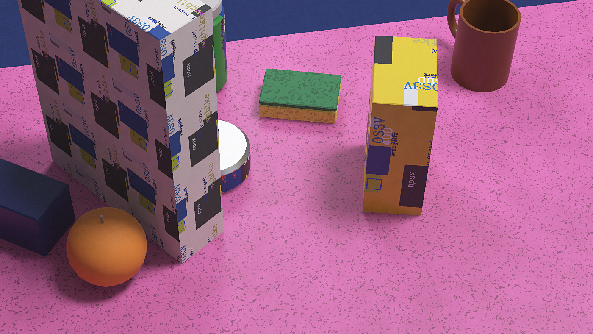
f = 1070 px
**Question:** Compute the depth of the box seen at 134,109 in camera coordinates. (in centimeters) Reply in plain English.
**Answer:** Around 95 centimeters.

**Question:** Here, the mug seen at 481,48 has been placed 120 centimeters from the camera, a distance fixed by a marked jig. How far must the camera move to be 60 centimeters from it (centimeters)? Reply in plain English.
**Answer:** That would be 60 centimeters.

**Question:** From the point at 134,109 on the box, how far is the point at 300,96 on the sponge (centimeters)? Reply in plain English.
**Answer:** I get 29 centimeters.

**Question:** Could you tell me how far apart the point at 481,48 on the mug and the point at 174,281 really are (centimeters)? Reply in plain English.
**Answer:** I get 44 centimeters.

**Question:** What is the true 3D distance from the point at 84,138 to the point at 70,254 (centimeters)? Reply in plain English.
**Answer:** Straight line: 12 centimeters.

